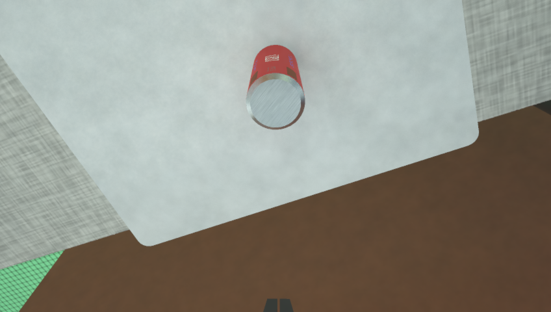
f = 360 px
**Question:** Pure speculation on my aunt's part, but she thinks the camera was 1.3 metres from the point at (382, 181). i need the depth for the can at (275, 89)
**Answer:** 0.309 metres

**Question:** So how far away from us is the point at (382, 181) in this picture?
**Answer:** 1.011 metres

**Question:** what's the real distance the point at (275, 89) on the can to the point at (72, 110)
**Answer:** 0.303 metres

